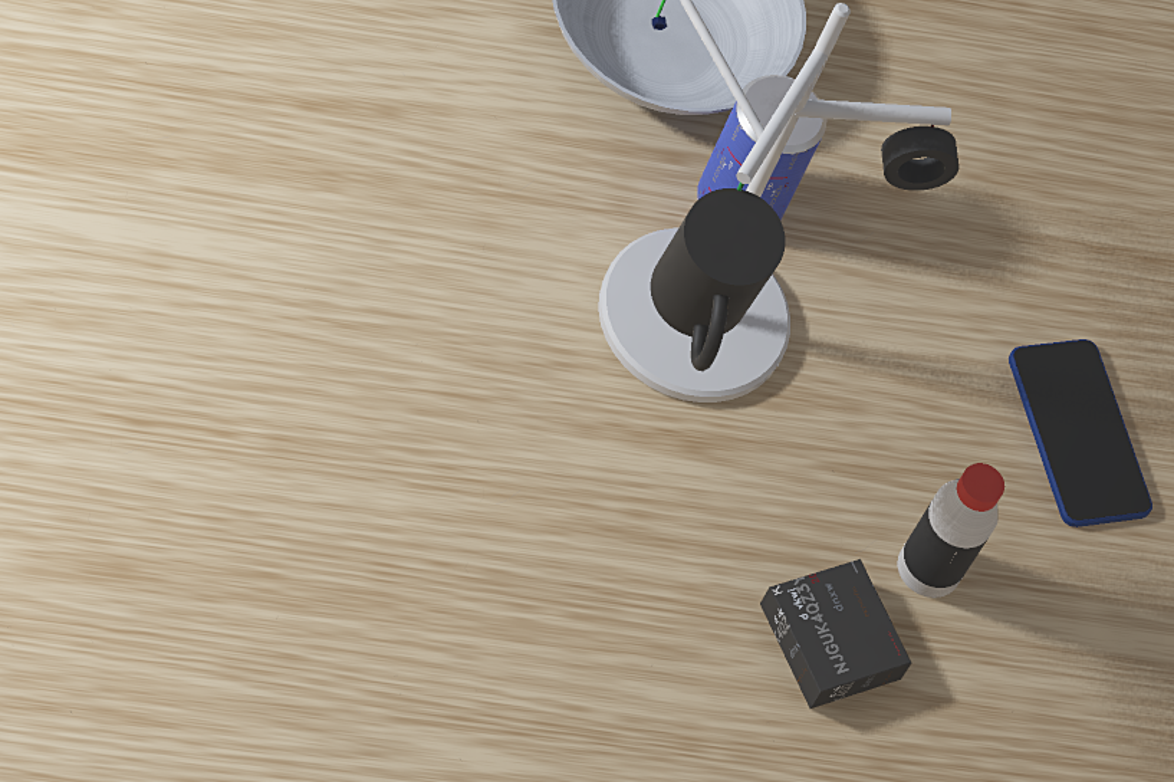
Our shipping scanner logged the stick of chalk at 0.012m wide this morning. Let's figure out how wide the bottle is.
0.04m

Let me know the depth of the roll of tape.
2.69m

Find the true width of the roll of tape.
0.05m

